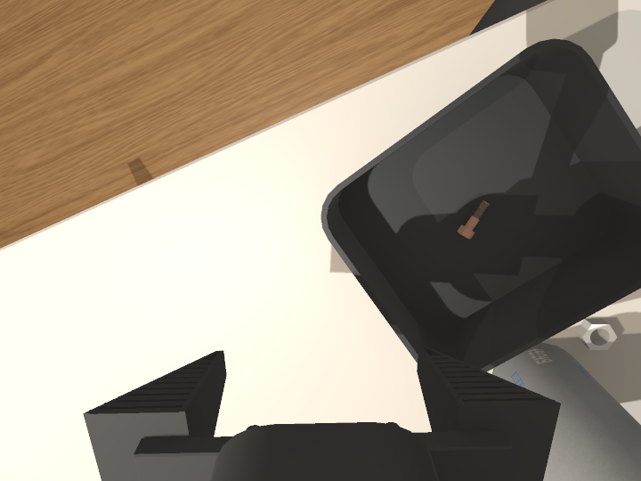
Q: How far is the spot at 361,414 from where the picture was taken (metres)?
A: 0.275
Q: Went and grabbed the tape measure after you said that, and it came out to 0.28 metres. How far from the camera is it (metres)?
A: 0.28
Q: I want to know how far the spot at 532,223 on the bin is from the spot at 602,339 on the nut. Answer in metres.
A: 0.083
